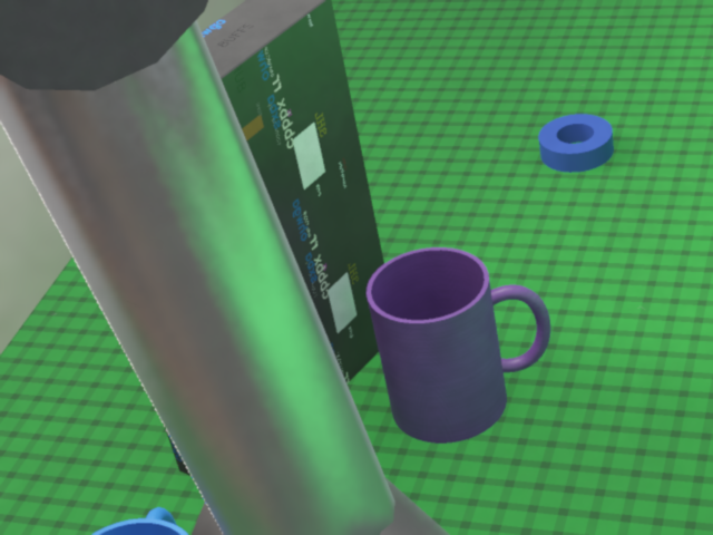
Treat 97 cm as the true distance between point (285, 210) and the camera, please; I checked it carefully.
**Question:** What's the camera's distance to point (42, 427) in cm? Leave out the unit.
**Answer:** 110

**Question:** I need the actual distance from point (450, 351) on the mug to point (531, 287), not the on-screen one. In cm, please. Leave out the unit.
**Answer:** 18.8

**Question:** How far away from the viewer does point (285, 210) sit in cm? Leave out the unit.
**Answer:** 97

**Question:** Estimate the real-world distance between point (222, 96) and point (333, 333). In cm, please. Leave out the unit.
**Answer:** 51.7

